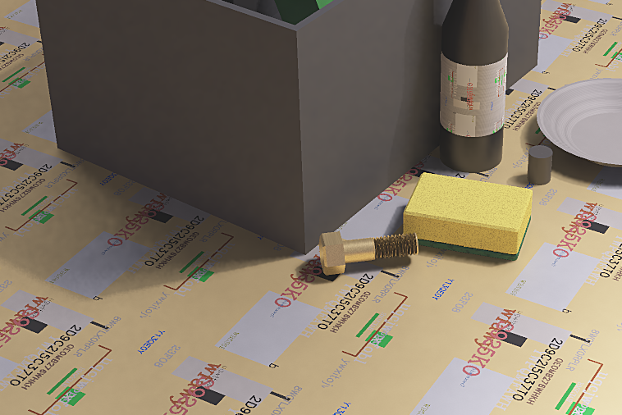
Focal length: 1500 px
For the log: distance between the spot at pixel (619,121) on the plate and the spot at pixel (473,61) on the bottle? Roughly 0.21 m.
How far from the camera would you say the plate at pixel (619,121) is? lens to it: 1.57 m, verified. 1.57 m.
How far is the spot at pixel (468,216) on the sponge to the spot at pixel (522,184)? Roughly 0.13 m.
